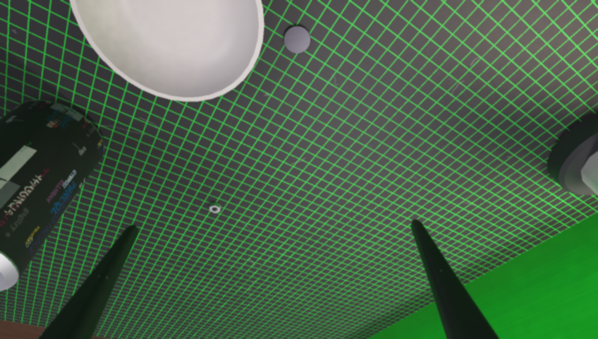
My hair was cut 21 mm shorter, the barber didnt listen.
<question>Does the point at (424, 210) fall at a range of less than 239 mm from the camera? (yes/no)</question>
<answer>no</answer>
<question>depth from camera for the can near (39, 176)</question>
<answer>195 mm</answer>
